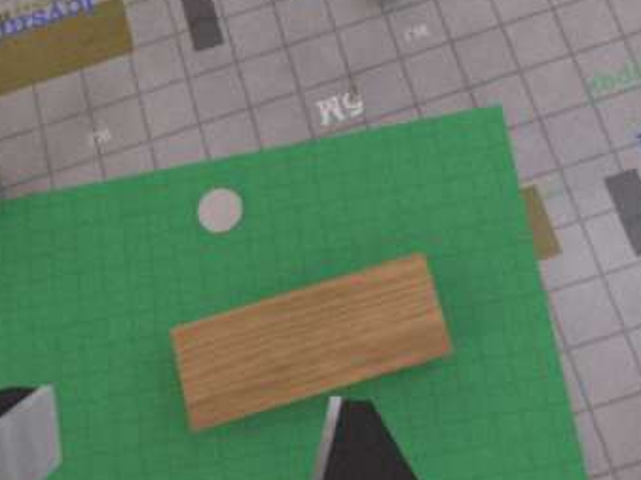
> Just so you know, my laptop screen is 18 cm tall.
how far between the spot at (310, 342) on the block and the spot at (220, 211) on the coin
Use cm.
about 9.2 cm
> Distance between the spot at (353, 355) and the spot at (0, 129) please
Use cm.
about 23.7 cm
